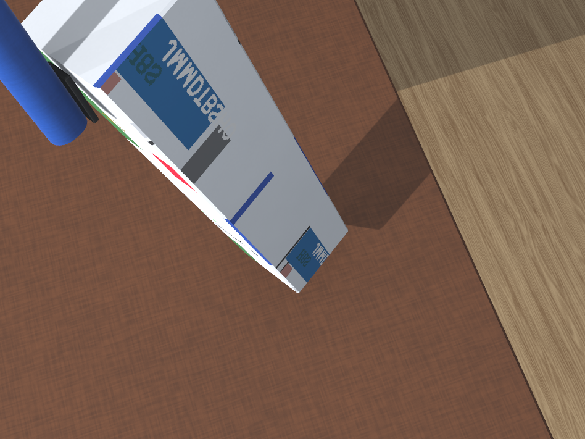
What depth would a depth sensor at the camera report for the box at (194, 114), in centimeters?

The depth is 20 cm.

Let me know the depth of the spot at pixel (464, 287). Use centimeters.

The spot at pixel (464, 287) sits about 35.9 cm away.

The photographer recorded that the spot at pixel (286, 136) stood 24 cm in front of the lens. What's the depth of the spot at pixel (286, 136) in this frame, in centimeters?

From what you told me, 24 cm.

